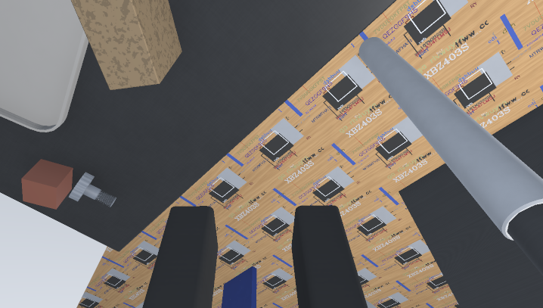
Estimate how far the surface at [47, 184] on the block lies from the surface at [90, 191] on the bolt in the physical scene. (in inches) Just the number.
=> 1.9
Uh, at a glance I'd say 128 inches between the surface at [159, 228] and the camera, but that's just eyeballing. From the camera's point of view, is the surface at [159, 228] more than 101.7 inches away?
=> No.
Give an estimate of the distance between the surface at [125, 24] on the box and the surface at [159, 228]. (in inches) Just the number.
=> 62.4
